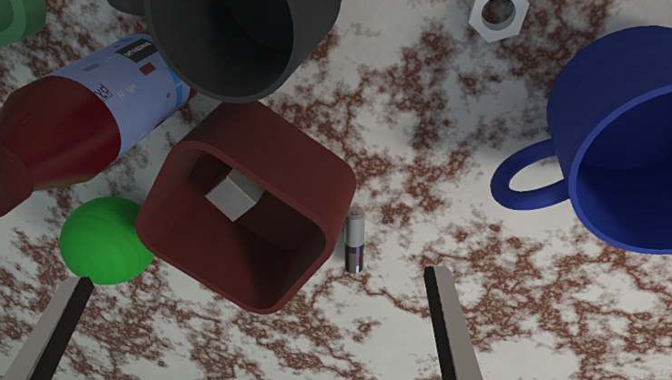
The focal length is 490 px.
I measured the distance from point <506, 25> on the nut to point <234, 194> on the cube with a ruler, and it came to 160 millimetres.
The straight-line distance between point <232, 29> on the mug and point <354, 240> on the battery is 132 millimetres.
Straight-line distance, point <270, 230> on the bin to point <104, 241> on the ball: 95 millimetres.
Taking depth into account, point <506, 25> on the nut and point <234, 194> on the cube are 160 millimetres apart.
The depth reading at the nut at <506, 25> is 205 millimetres.
